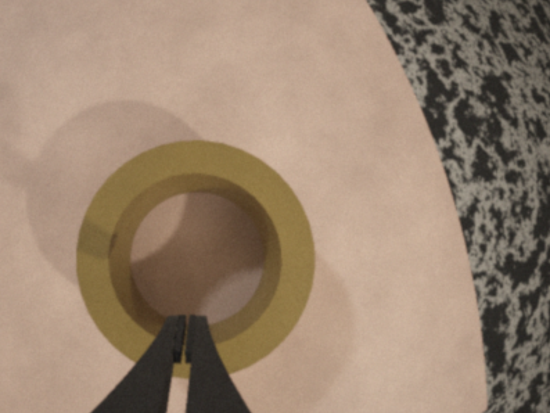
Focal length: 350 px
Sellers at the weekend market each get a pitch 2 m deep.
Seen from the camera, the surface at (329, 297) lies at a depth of 0.205 m.
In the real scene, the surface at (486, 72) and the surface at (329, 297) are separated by 1.606 m, point to point.
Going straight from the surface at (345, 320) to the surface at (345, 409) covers 0.06 m.
